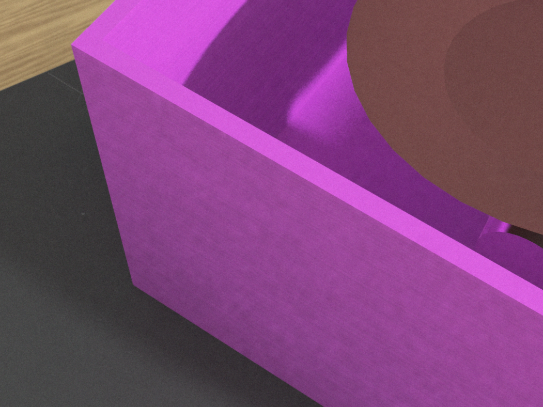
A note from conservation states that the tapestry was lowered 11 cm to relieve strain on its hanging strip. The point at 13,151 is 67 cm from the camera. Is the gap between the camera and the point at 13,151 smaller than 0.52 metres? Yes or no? no
